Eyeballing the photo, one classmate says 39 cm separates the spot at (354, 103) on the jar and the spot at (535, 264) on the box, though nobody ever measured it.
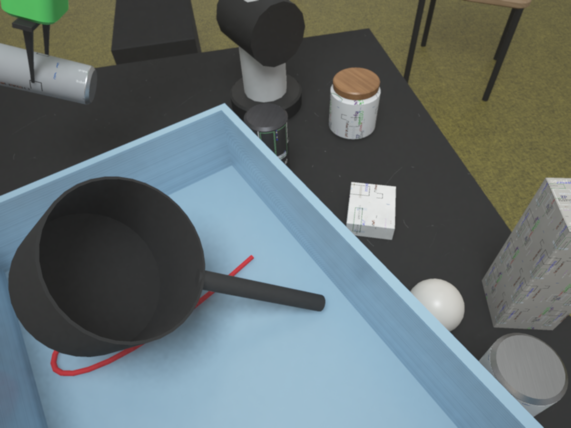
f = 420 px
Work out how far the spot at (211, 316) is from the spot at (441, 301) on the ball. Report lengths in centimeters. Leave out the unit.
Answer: 28.6
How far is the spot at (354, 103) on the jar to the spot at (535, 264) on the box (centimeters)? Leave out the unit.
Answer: 38.6
